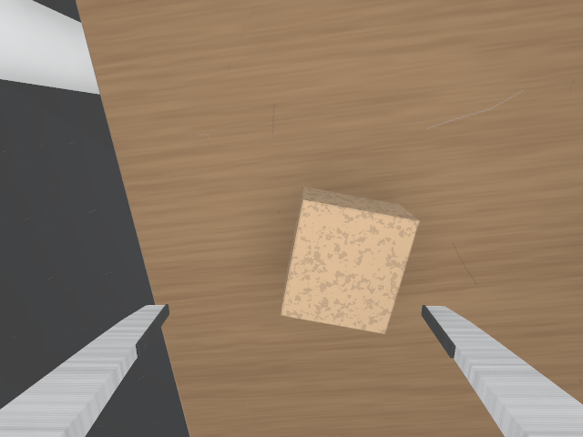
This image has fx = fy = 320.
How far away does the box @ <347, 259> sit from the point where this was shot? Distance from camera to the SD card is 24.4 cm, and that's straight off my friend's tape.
15.5 cm
